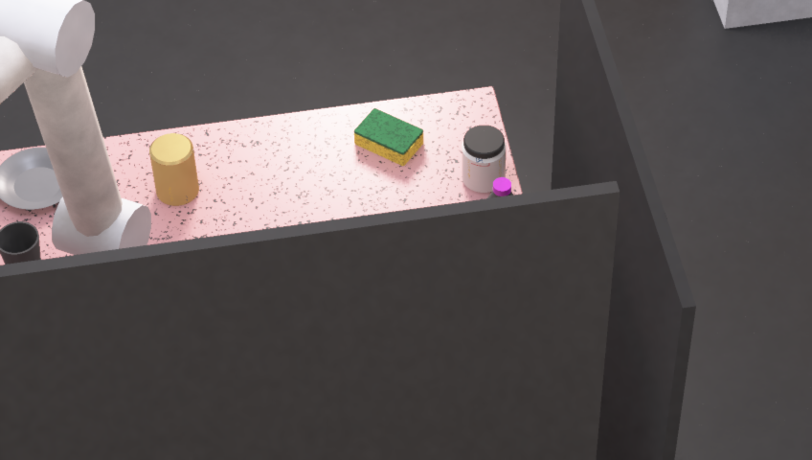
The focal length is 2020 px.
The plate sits 3.49 m from the camera.
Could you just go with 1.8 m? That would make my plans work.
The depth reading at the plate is 3.49 m.
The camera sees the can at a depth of 3.38 m.
